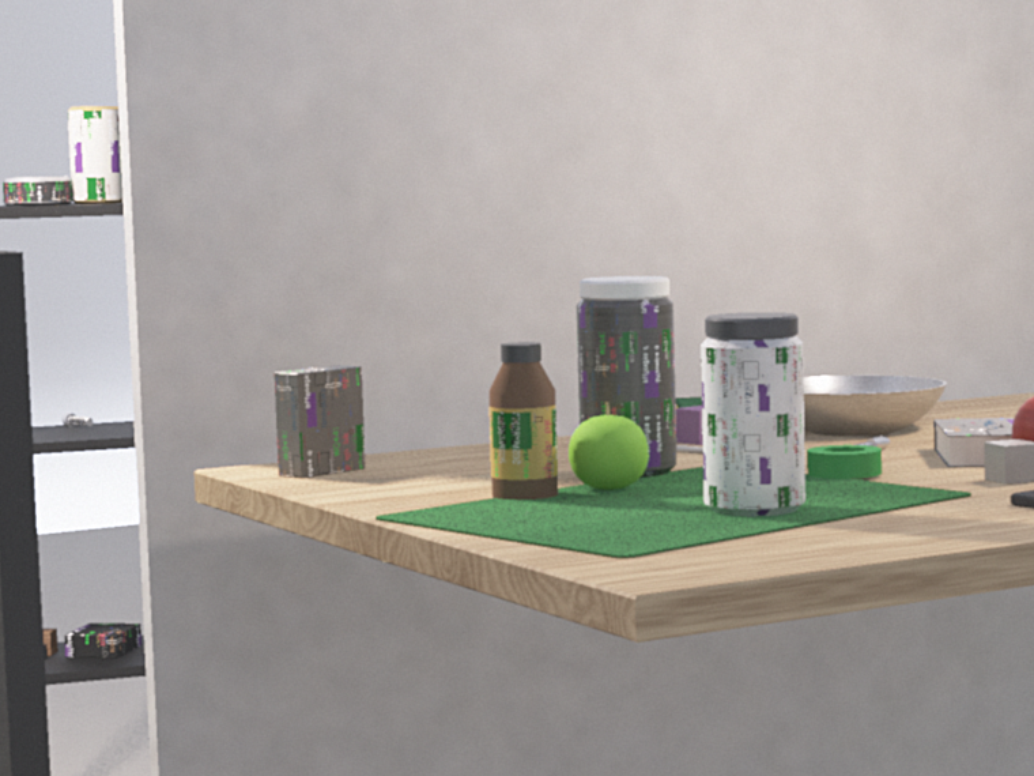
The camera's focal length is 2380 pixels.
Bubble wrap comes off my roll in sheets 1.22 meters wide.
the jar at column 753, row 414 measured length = 0.14 meters
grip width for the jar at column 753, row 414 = 0.07 meters
